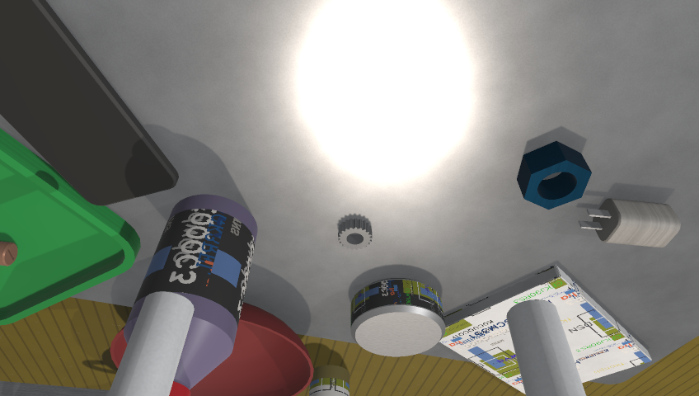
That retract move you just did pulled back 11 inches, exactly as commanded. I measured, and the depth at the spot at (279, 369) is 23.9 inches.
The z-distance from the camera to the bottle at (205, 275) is 14.3 inches.
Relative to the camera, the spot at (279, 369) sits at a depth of 23.9 inches.
